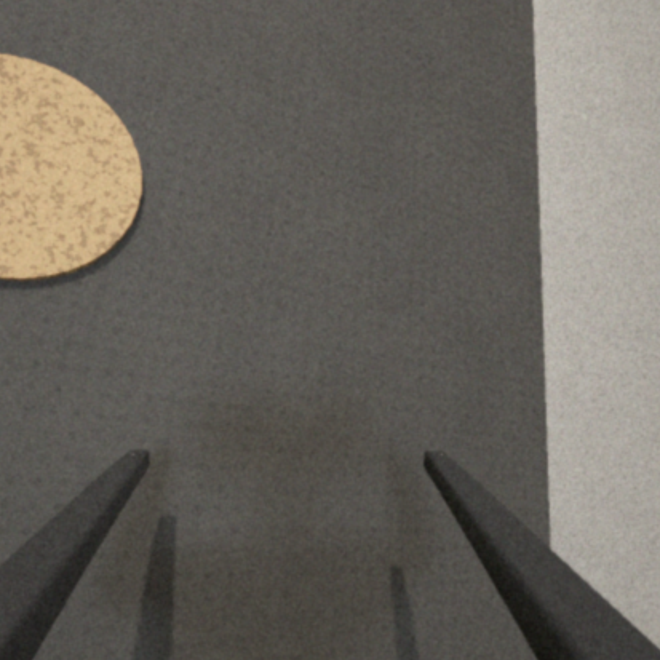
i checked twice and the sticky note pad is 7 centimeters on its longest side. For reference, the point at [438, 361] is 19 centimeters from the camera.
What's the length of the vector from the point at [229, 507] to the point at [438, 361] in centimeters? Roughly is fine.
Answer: 11 centimeters
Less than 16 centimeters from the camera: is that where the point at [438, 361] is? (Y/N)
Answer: N
